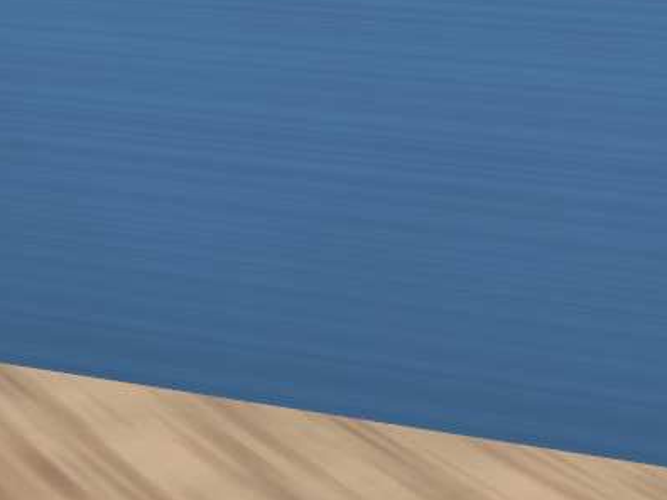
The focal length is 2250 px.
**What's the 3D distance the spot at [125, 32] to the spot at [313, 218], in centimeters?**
around 5 cm

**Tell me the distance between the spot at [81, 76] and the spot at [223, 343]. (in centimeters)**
around 5.7 cm

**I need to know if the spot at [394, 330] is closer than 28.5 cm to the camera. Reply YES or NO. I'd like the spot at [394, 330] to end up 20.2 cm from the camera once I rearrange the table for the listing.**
NO

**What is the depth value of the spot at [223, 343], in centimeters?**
around 42.1 cm

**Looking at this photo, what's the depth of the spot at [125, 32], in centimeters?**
around 41.7 cm

